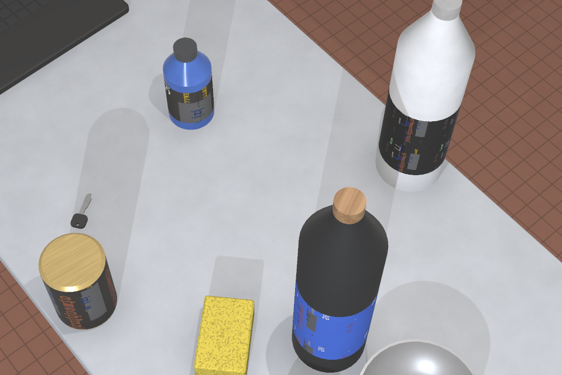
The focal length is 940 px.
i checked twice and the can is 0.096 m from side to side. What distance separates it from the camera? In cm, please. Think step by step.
True size = 9.6 cm (as stated)
Endpoints: (47, 291), (109, 270)
Apparent size = sqrt((109 - 47)**2 + (291 - 270)**2) = 65 px
Depth = focal length * true size / apparent size = 940 * 9.6 / 65 = 138.8 cm
